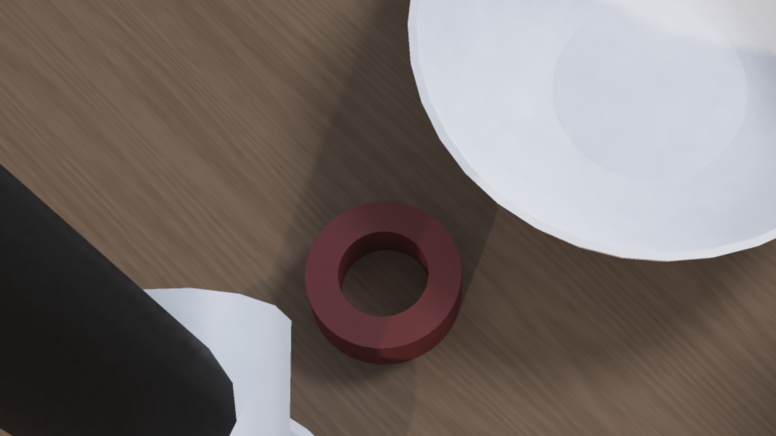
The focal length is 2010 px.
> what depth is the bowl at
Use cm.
75.9 centimeters.
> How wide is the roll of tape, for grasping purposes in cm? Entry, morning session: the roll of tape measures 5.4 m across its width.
5.4 m can't be right. It looks like about 5.4 centimeters.
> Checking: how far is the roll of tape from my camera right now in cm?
71.8 centimeters.
